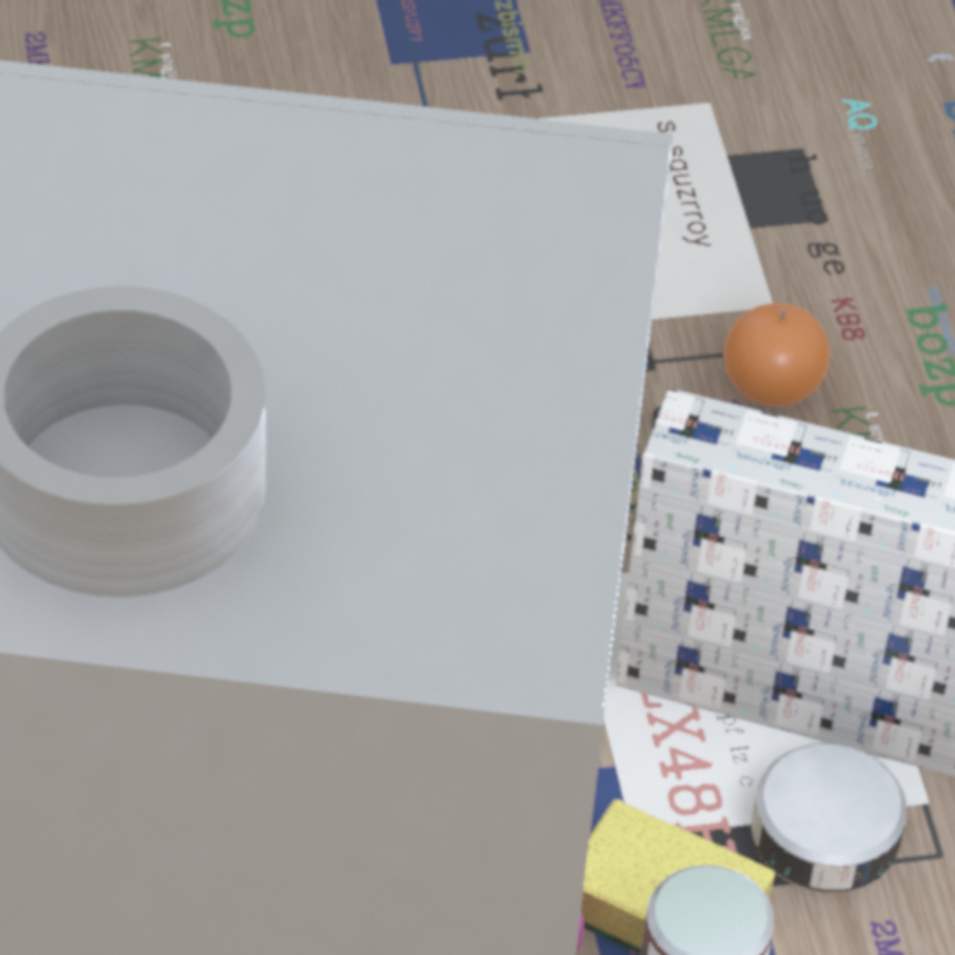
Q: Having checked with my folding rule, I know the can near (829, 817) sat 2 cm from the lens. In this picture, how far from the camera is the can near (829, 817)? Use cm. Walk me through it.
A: 2 cm can't be right, so I'll go by the picture.
Real size ≈ 8.4 cm
Opposite edges: (756, 803), (903, 832)
Apparent size = sqrt((903 - 756)^2 + (832 - 803)^2) = 150 px
Focal length ≈ 3570 px
Depth = focal length * real size / apparent size = 3570 * 8.4 / 150 = 199.9 cm
